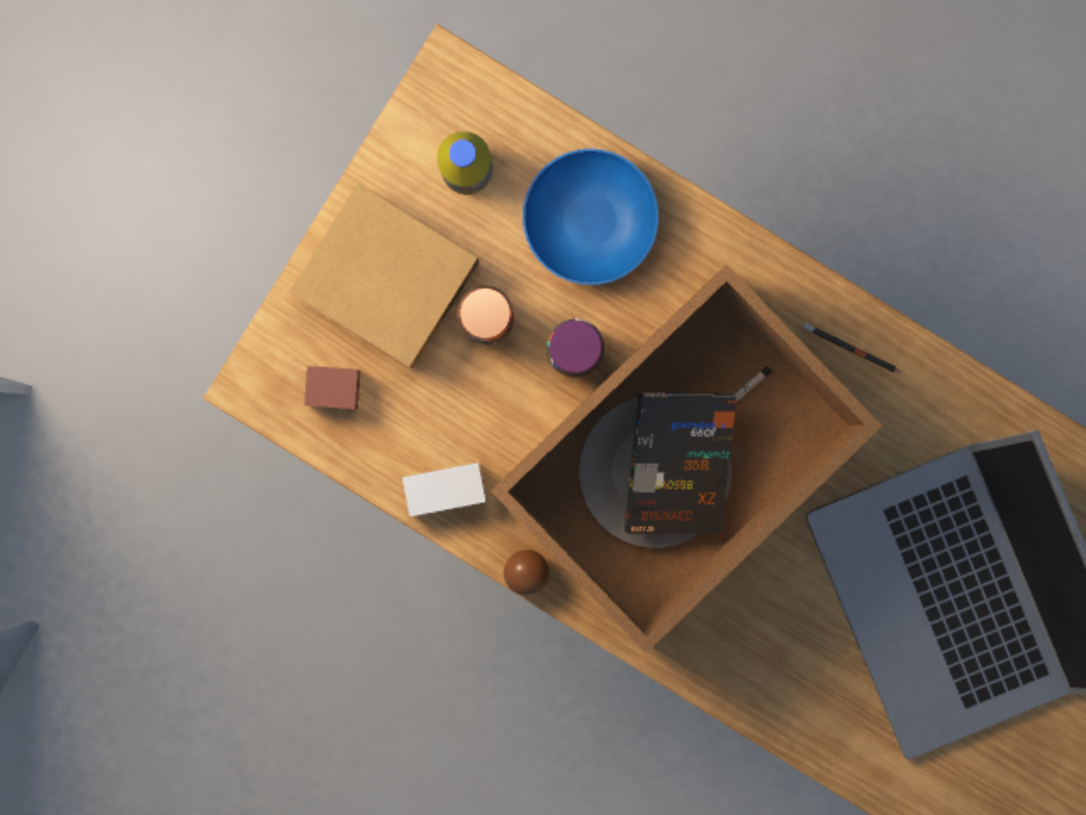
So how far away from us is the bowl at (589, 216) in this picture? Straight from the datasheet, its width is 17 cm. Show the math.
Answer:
Physical span = 17.0 cm (as stated)
Edges: (523, 216), (657, 216)
Apparent span = 657 - 523 = 134 px
Focal length ≈ 2550 px
Distance = focal length · physical span / apparent span = 2550 · 17.0 / 134 = 323.5 cm
